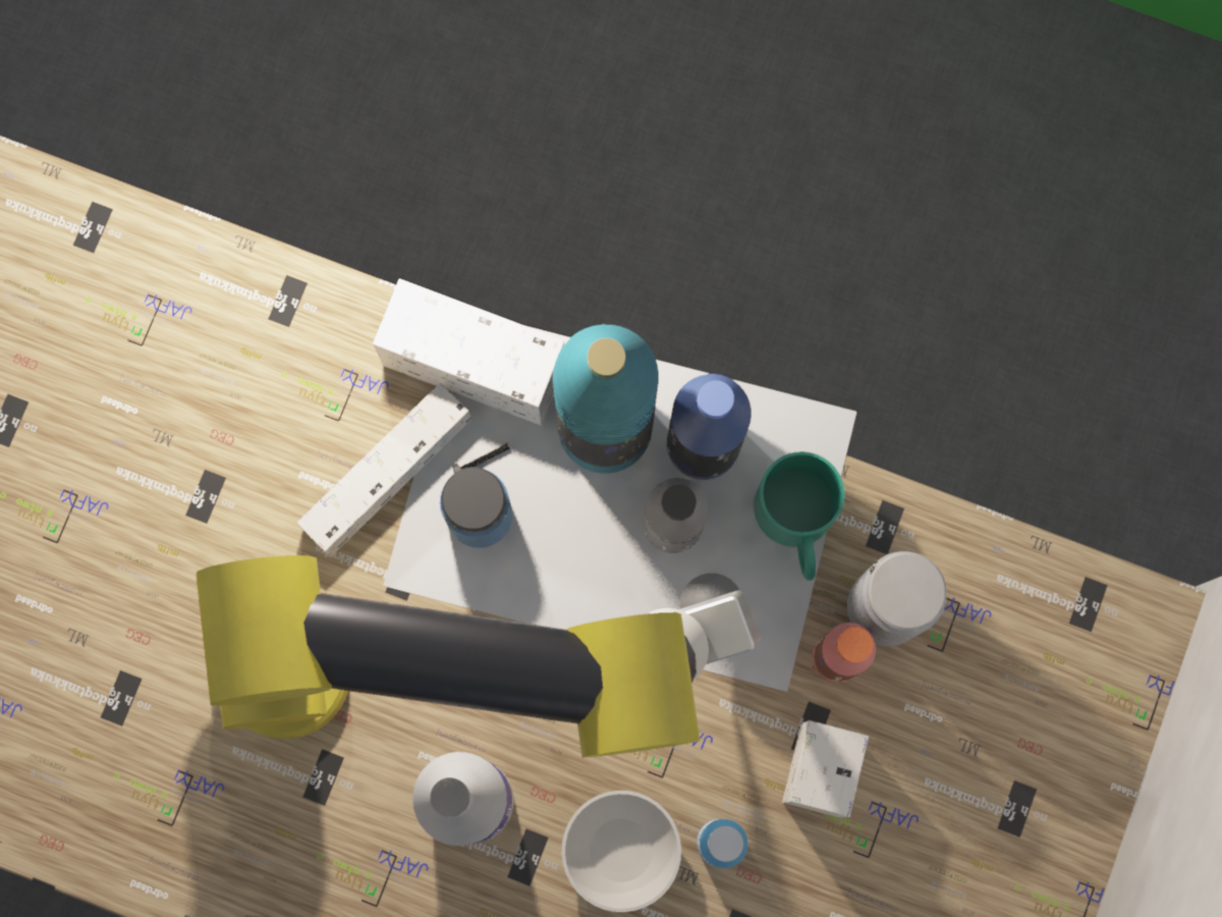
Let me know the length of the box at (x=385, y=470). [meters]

about 0.18 m

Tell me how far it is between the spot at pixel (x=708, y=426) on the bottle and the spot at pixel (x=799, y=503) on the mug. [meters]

about 0.21 m

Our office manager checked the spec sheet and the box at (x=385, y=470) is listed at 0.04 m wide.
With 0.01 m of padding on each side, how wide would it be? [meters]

0.06 m

